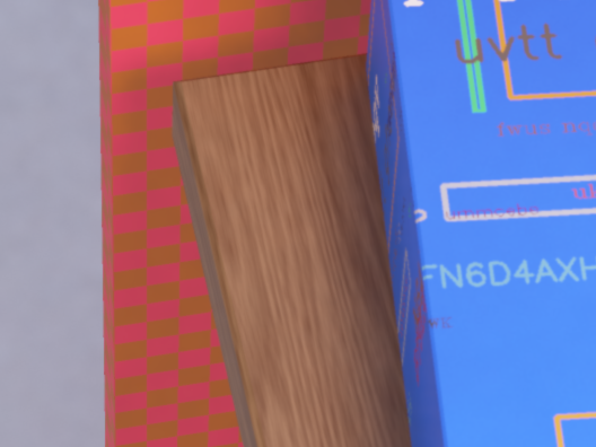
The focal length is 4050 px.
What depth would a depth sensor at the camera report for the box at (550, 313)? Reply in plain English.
The box at (550, 313) has a depth from the camera of 1 m.
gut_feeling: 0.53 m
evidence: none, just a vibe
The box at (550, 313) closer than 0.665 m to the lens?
No.
